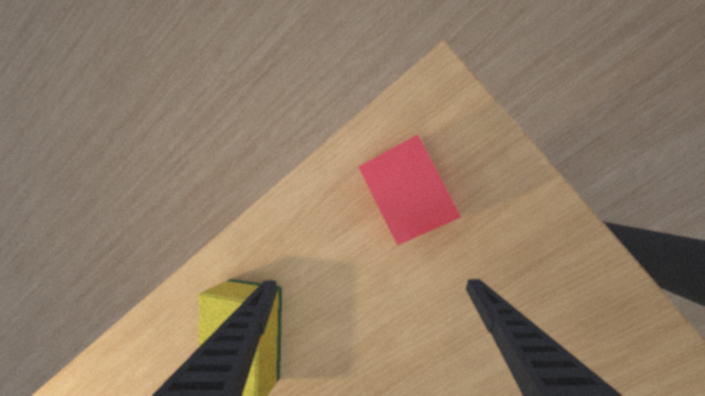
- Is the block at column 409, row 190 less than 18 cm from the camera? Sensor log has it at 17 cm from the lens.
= Yes
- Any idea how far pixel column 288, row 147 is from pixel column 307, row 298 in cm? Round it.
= 89
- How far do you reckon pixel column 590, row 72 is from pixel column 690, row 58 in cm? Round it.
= 22
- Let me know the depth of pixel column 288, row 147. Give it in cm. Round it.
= 104
